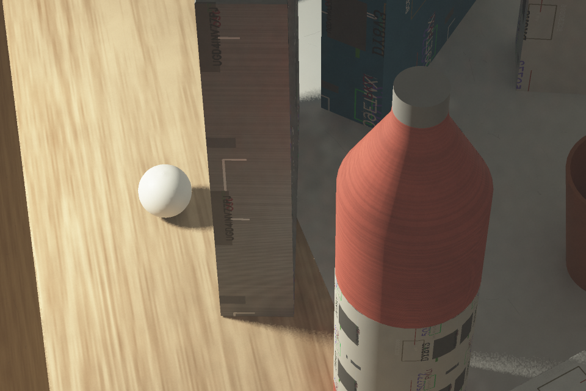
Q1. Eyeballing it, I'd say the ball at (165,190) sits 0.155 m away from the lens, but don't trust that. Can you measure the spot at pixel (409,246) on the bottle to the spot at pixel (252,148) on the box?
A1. 0.158 m.

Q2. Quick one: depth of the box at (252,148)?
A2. 0.939 m.

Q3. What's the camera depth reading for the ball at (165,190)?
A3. 1.108 m.

